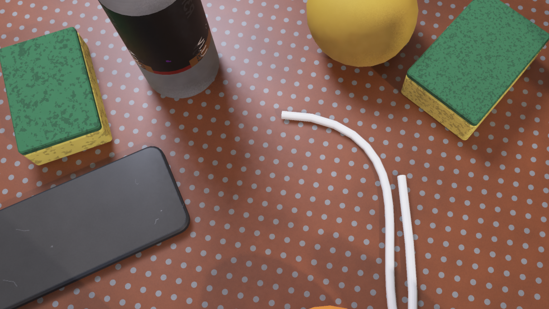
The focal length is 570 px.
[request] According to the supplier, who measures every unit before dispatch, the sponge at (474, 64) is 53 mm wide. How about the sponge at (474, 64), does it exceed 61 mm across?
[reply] no
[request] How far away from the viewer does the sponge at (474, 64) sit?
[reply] 344 mm
